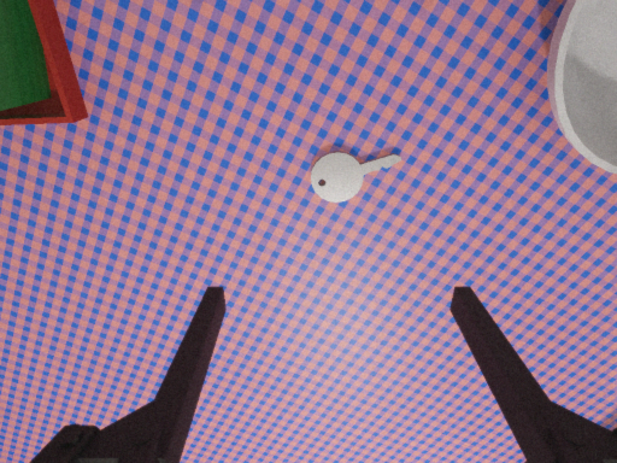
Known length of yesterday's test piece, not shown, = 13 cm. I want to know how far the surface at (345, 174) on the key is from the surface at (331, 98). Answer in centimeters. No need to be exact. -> 4 cm
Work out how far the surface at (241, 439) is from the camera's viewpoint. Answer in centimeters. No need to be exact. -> 31 cm
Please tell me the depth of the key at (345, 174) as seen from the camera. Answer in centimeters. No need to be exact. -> 20 cm
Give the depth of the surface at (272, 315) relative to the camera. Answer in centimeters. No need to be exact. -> 25 cm
